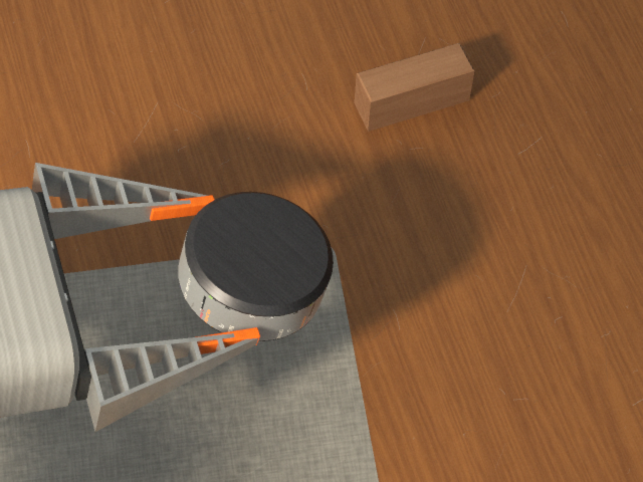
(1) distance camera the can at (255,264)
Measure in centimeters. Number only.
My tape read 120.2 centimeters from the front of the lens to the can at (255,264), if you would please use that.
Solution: 120.2
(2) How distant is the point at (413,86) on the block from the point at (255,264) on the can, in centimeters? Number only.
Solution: 31.8
